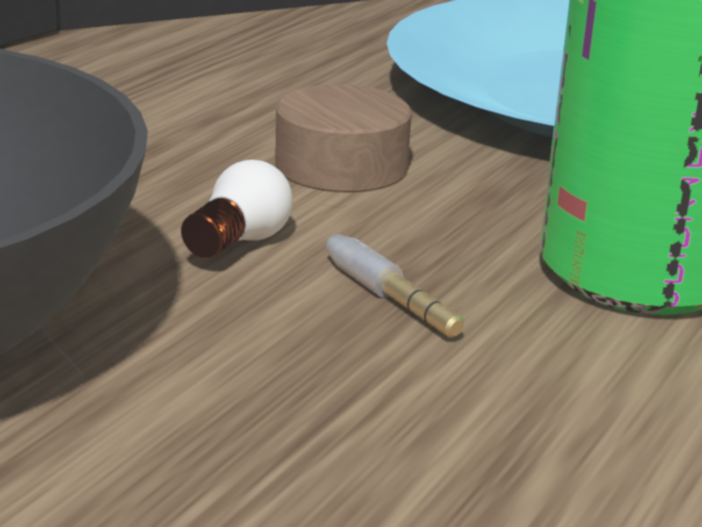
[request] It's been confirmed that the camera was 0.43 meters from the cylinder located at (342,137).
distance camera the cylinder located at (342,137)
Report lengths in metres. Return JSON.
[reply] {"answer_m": 0.43}
